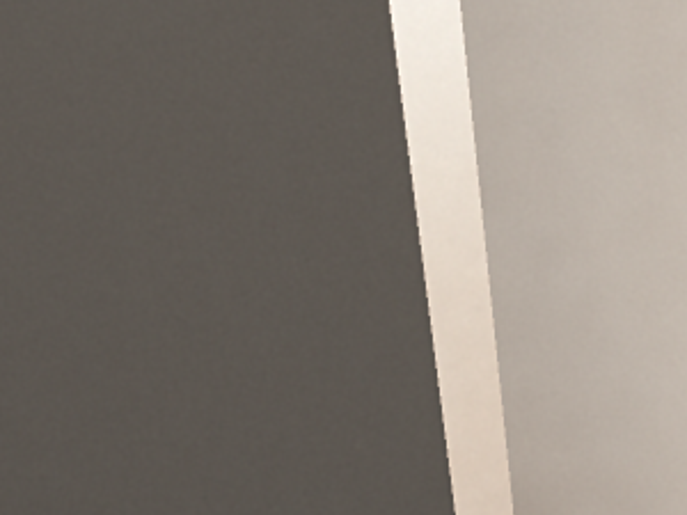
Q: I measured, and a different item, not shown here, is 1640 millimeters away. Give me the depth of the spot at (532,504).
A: Around 331 millimeters.
